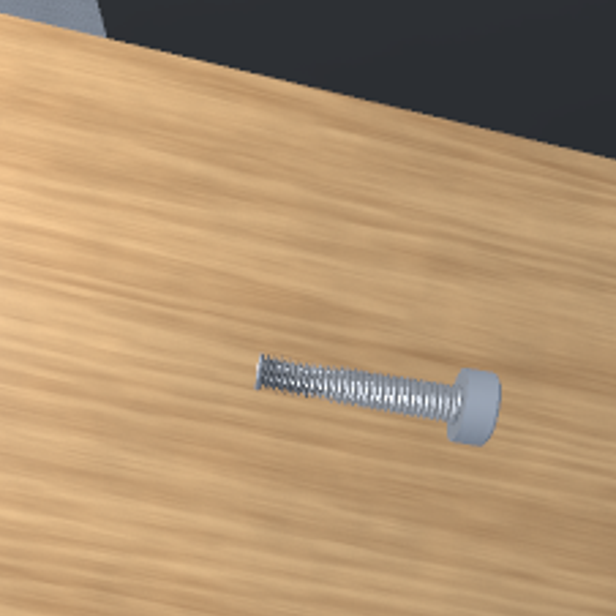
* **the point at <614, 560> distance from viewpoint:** 37.7 cm
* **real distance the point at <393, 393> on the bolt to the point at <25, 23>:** 29.1 cm
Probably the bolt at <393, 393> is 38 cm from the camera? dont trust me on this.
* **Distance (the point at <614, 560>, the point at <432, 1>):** 65.4 cm
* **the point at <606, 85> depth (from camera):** 91.6 cm
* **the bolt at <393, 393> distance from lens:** 37.6 cm
